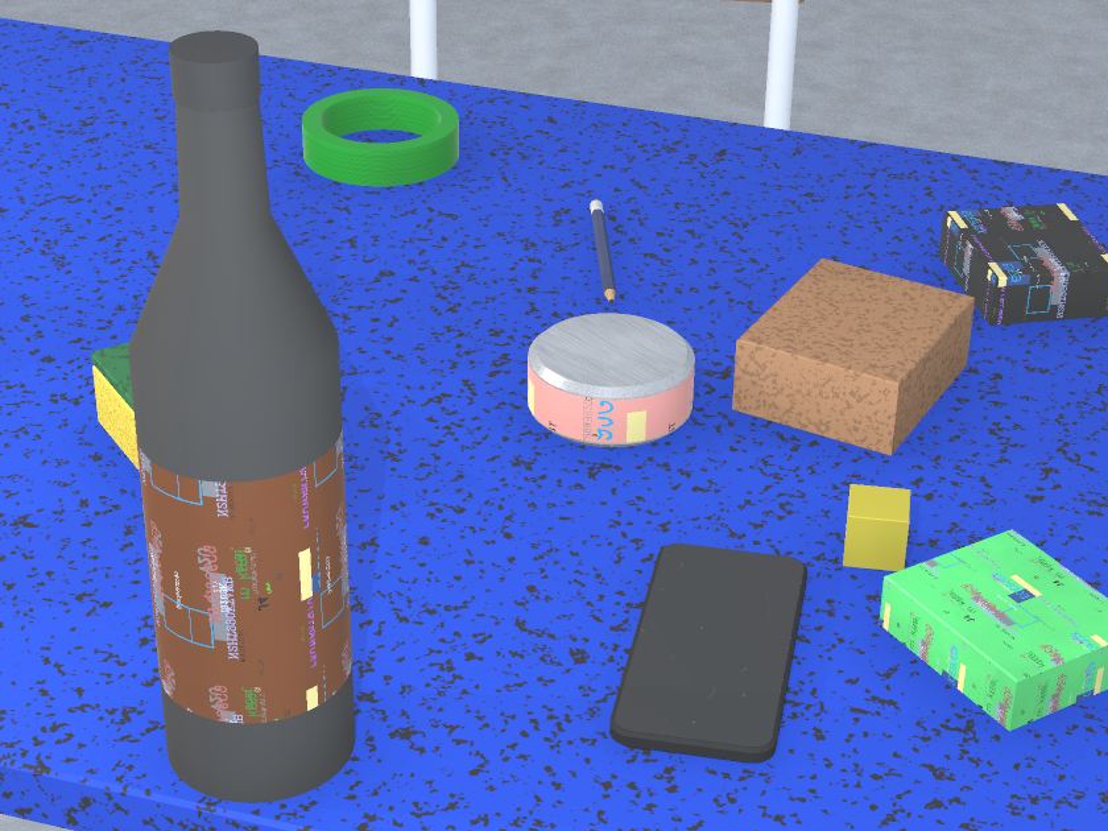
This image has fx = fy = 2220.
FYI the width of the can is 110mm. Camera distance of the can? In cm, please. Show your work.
Actual size: about 11.0 cm, as given
Edge pixels: (528, 379), (693, 379)
Size in pixels = 693 - 528 = 165 px
Depth = focal length * actual size / size in pixels = 2220 * 11.0 / 165 = 148.0 cm
